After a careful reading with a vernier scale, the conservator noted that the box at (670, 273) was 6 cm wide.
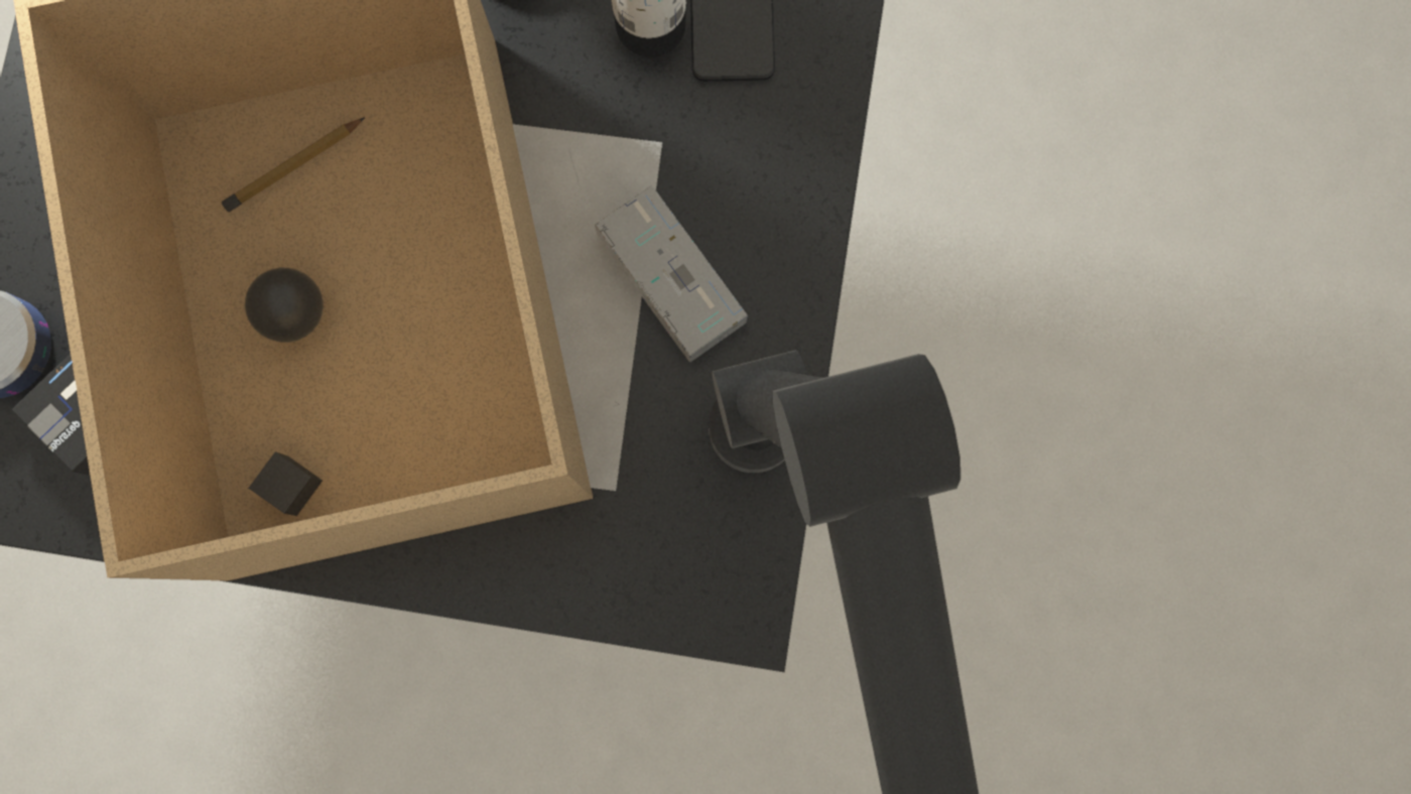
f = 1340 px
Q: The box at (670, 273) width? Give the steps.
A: Physical span ≈ 6.0 cm (given)
So the width is 6.0 cm.
